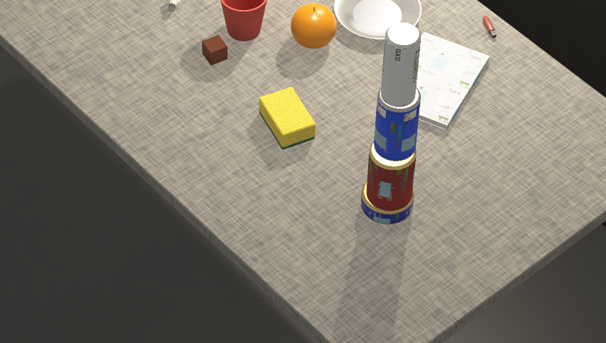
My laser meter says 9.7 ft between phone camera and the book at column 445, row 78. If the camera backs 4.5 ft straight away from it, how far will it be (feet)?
14.2 ft
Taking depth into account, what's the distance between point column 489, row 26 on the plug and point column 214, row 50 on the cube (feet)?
About 1.5 ft
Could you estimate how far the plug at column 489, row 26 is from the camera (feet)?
About 10 ft
